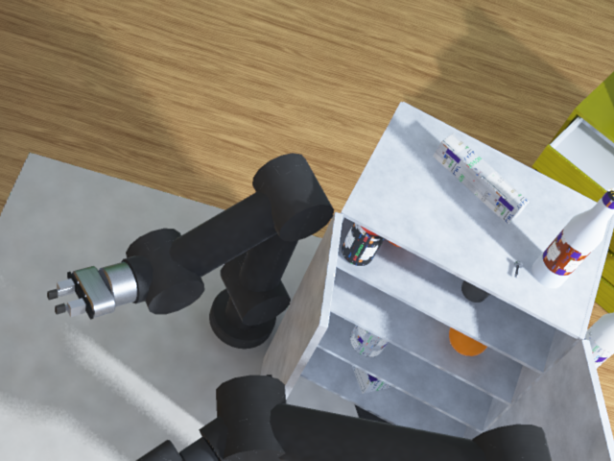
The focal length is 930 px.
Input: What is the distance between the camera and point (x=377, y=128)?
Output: About 11.3 feet.
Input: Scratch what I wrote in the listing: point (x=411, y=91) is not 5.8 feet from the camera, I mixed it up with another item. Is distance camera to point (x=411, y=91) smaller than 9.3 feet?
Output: No.
